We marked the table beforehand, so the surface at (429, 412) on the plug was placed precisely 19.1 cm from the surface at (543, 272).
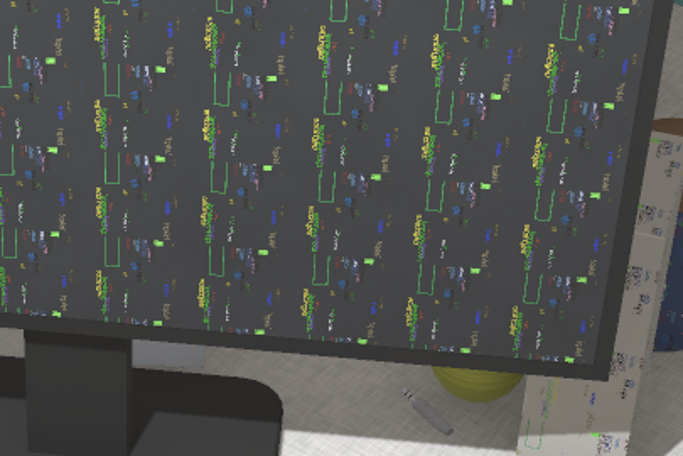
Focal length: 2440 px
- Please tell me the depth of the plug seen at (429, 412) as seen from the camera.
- 138.7 cm.
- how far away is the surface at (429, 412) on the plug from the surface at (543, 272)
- 19.1 cm.
